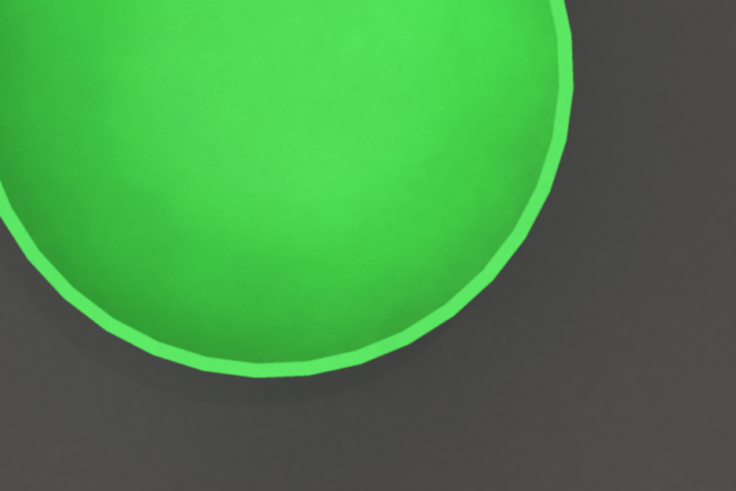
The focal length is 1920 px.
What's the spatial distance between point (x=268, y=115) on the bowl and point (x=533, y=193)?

7.5 centimetres

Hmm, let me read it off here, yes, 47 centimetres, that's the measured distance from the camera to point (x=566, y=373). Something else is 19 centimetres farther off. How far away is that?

66 centimetres

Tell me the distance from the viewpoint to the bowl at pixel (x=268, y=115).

46.4 centimetres

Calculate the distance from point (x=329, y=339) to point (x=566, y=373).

6.9 centimetres

